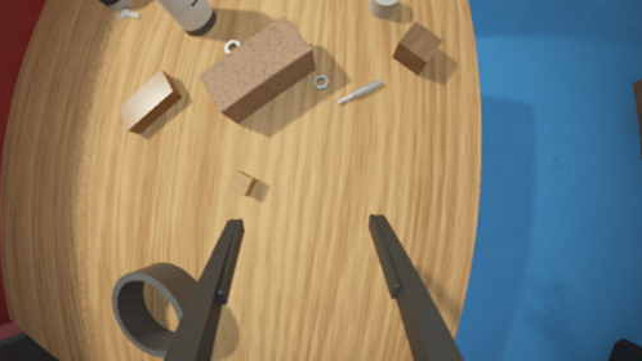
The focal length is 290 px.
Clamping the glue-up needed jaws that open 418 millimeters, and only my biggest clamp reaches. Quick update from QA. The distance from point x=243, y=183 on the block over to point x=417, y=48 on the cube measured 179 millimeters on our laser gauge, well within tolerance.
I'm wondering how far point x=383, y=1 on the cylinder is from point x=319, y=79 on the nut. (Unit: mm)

94

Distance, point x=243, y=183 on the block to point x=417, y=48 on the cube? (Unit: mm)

179

